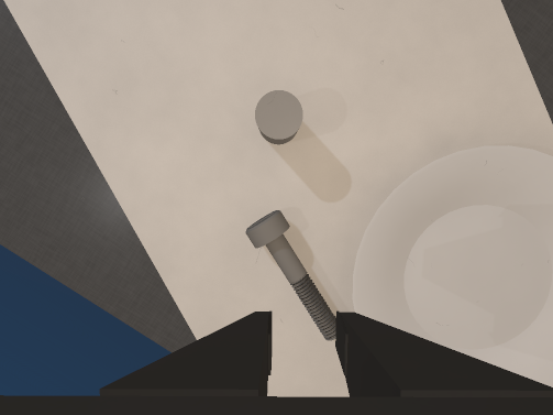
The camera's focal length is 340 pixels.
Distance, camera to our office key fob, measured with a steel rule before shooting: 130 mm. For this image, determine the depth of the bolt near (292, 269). I'd say 249 mm.
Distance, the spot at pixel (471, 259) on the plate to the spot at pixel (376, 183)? Approximately 95 mm.
